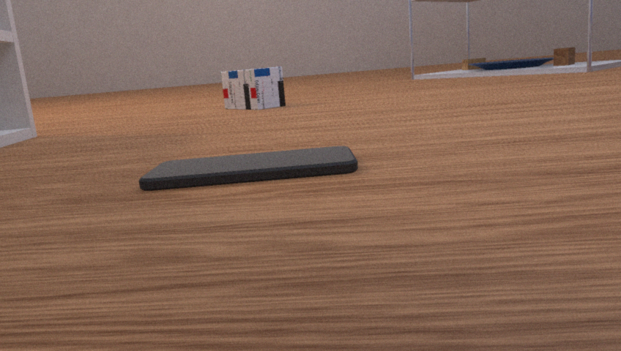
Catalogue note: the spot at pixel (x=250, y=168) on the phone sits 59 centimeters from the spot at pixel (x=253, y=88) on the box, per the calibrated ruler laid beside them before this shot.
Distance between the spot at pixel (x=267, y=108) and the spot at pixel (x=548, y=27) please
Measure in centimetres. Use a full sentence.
The distance from the spot at pixel (x=267, y=108) to the spot at pixel (x=548, y=27) is 312.7 centimetres.

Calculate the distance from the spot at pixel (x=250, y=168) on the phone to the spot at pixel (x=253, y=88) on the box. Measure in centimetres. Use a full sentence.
From the spot at pixel (x=250, y=168) on the phone to the spot at pixel (x=253, y=88) on the box it is 59 centimetres.

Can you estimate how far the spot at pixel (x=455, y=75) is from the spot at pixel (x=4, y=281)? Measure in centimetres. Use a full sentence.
A string stretched from the spot at pixel (x=4, y=281) to the spot at pixel (x=455, y=75) would measure 140.2 centimetres.

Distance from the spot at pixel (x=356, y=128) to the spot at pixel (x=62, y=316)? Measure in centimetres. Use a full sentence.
The 3D distance between the spot at pixel (x=62, y=316) and the spot at pixel (x=356, y=128) comes to 41.4 centimetres.

